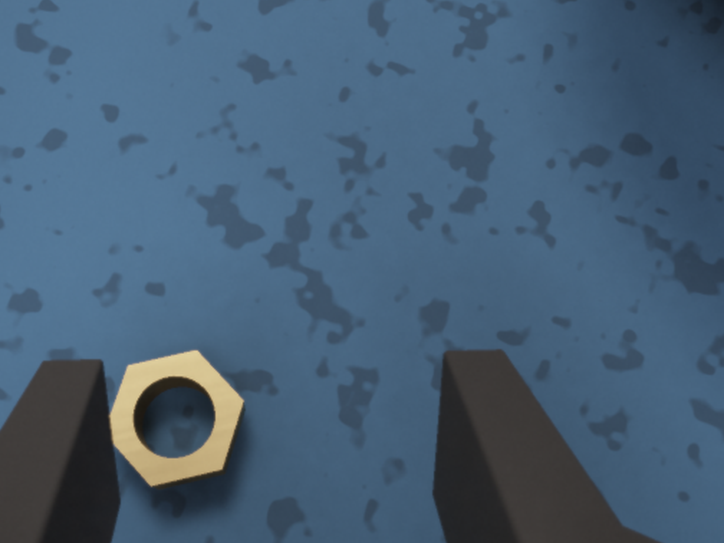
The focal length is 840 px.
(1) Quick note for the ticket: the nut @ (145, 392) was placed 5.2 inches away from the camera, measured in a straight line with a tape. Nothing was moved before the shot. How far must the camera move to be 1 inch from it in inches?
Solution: 4.2 inches
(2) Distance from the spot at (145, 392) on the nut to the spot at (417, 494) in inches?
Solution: around 1.9 inches
